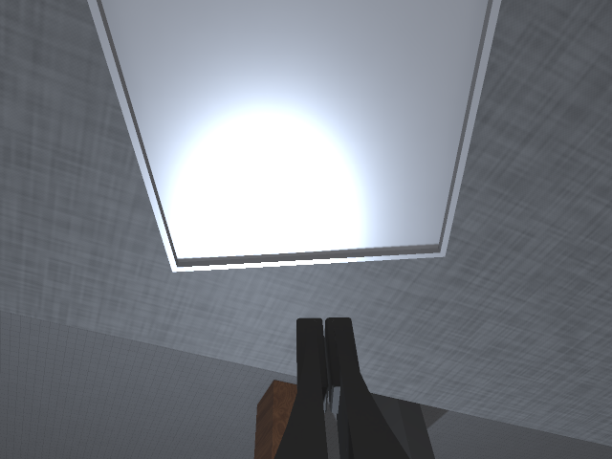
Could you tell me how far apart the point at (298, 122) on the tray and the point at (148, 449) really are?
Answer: 211.1 cm
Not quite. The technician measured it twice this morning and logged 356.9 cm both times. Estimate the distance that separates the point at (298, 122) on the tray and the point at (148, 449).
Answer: 356.9 cm
